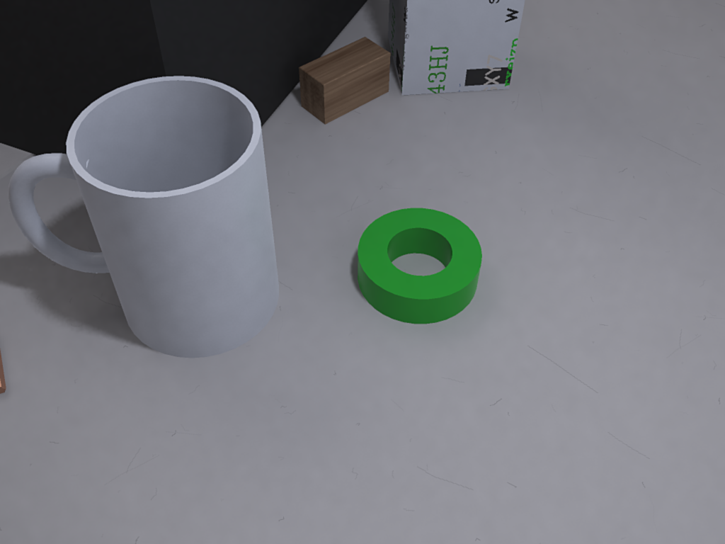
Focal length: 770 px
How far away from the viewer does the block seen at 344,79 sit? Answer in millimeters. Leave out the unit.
460
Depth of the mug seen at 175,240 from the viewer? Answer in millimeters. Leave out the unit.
299
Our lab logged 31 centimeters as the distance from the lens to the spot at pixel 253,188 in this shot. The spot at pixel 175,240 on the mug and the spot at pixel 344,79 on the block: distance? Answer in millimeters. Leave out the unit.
201
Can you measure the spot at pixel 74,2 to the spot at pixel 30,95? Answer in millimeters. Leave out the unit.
83
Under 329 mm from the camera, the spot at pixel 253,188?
Yes
